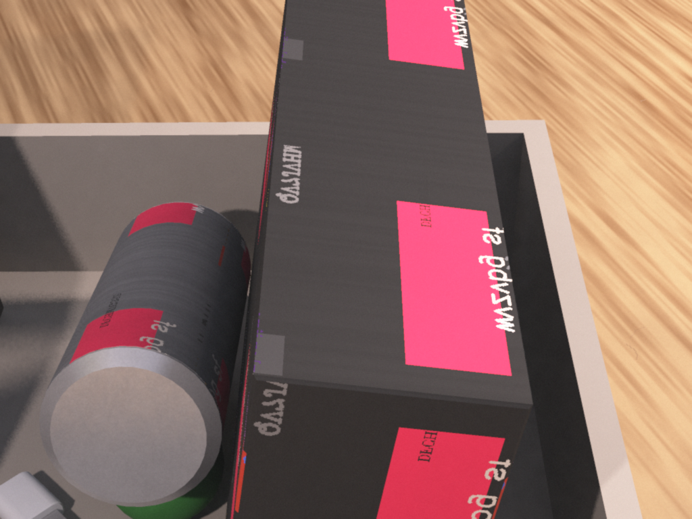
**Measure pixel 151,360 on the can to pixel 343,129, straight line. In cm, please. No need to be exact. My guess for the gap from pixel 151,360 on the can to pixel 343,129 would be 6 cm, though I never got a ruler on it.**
~8 cm

